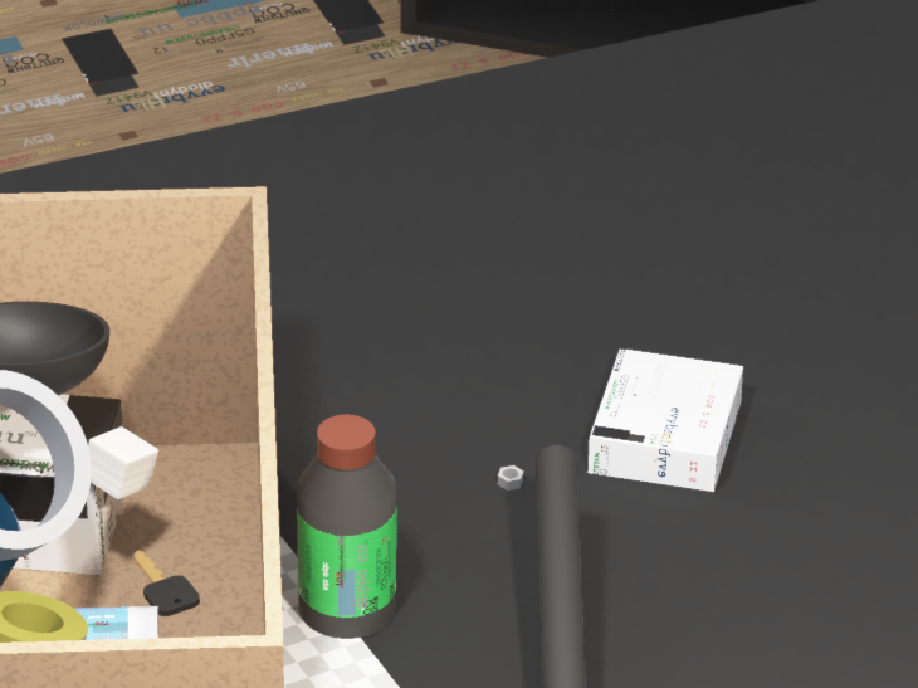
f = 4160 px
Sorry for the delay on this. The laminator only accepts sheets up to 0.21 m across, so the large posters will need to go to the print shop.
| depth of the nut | 2.3 m |
